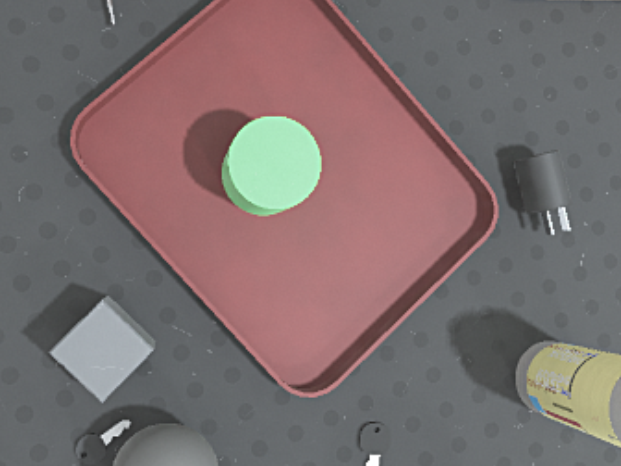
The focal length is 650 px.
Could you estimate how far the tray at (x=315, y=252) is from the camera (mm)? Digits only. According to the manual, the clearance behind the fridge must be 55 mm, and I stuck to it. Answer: 451
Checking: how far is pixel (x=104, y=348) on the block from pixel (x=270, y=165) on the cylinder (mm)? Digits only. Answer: 149
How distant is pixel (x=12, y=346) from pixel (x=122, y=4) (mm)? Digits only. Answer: 240
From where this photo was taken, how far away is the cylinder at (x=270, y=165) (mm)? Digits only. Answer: 394
